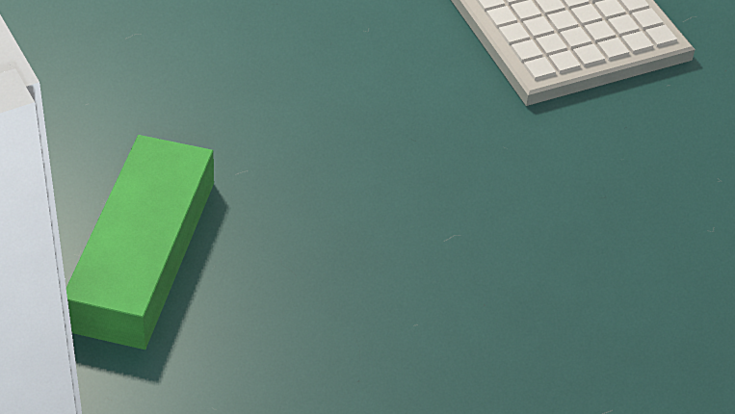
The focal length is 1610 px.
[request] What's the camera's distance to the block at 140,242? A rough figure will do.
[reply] around 96cm
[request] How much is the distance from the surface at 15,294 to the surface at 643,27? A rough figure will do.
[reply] around 80cm
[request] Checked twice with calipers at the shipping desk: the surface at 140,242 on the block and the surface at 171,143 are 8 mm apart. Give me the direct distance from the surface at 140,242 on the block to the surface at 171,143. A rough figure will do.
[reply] That 8 mm doesn't fit this picture. I'd estimate 8cm.
